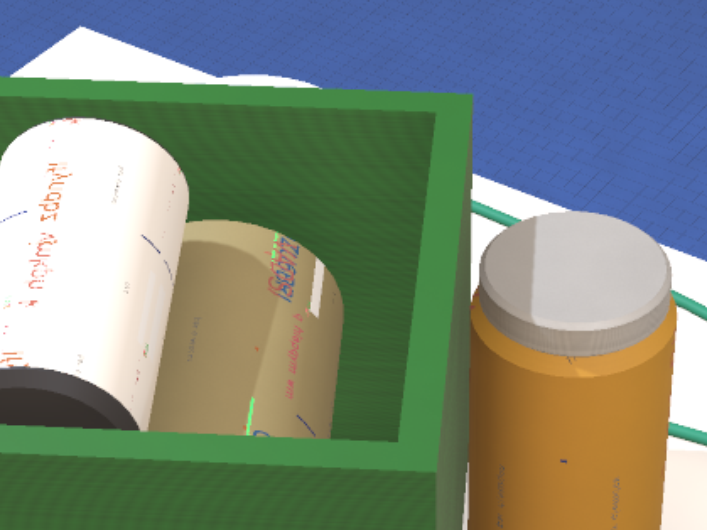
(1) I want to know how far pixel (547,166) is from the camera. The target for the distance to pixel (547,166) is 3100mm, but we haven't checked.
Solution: About 2438mm.
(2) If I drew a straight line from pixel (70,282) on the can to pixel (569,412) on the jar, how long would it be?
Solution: About 181mm.
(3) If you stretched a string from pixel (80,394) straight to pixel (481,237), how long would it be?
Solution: About 373mm.
